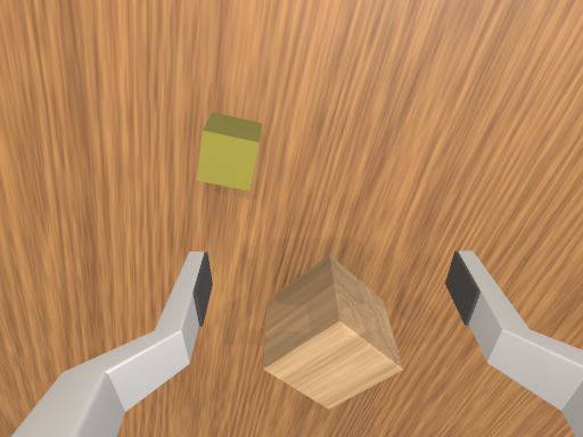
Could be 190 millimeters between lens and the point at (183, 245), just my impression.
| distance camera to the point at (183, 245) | 223 millimeters |
